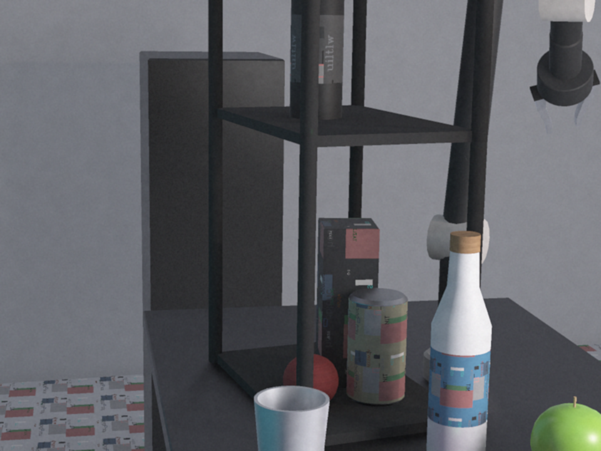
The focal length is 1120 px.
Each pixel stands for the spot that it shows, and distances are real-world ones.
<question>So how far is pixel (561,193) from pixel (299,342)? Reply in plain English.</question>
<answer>Between pixel (561,193) and pixel (299,342), the distance is 2915mm.</answer>
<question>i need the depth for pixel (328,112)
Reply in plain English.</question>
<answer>The camera is separated from pixel (328,112) by 1251mm.</answer>
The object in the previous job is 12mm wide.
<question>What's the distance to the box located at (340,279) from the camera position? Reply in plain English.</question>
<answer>The camera is separated from the box located at (340,279) by 1282mm.</answer>
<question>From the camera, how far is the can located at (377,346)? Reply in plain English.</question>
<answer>The camera sees the can located at (377,346) at a depth of 1231mm.</answer>
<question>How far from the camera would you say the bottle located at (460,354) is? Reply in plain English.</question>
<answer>The bottle located at (460,354) has a depth from the camera of 1099mm.</answer>
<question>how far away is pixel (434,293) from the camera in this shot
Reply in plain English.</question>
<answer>The distance from the camera to pixel (434,293) is 3840mm.</answer>
